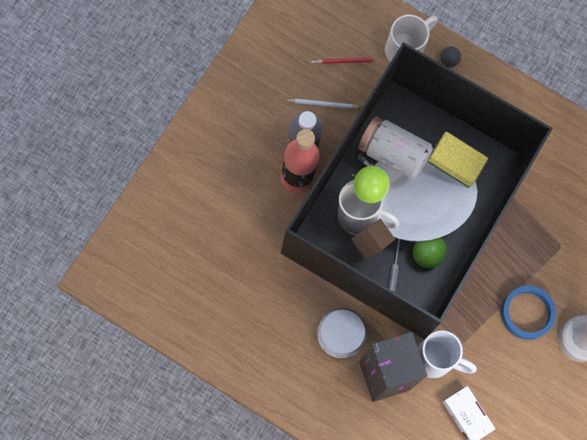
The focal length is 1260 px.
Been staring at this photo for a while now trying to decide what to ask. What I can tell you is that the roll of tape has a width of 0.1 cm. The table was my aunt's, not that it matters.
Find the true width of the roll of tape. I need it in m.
Roughly 0.1m. The 0.1 cm figure must have the wrong number or unit.
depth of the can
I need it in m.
2.2m
